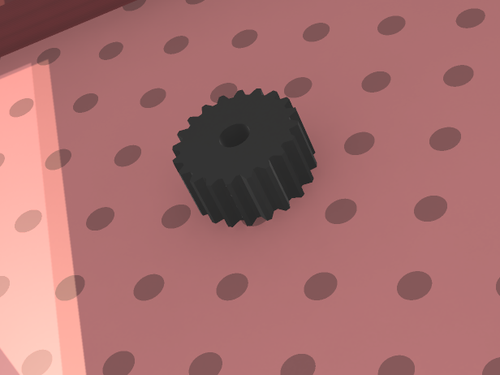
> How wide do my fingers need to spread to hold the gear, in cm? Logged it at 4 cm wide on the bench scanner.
4 cm
